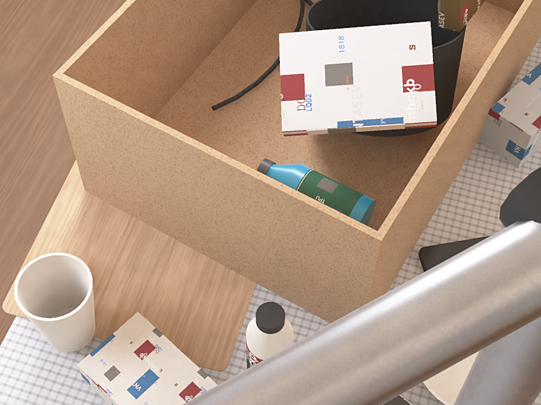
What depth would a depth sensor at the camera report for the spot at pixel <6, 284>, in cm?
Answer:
About 190.2cm
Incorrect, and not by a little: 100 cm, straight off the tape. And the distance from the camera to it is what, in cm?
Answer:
100cm
